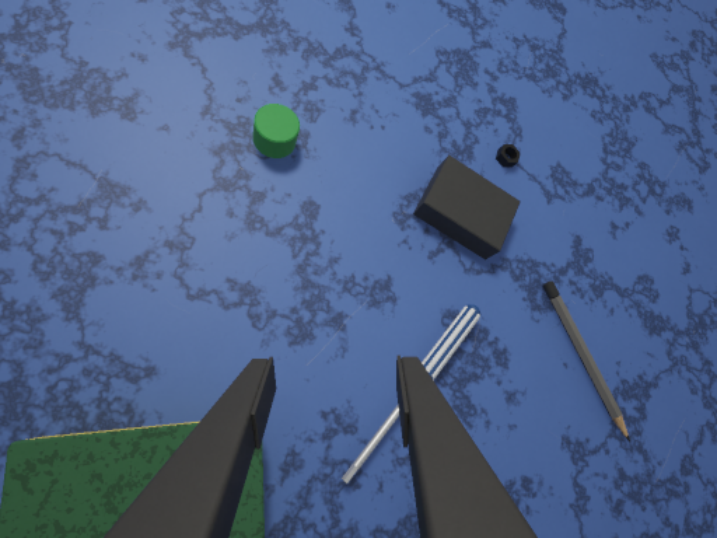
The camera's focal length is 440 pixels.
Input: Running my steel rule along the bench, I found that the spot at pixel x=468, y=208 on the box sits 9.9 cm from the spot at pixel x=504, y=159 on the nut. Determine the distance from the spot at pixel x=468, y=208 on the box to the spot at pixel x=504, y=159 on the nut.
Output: 9.9 cm
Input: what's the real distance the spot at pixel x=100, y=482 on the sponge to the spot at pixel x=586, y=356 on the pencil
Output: 42.7 cm
